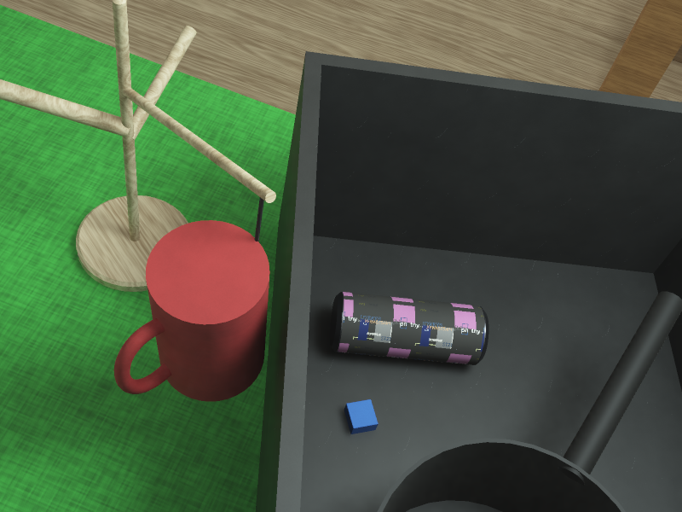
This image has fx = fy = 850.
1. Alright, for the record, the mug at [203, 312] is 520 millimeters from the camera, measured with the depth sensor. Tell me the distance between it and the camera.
The answer is 520 millimeters.
